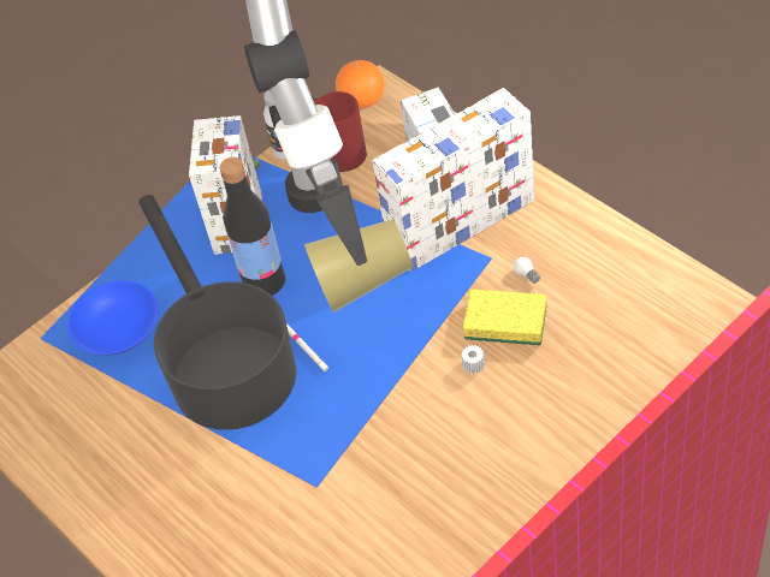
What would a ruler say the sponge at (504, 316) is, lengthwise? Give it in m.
0.1 m

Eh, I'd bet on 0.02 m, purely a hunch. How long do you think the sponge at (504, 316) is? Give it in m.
0.1 m

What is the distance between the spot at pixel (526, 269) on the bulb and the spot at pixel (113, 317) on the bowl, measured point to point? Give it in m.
0.57 m

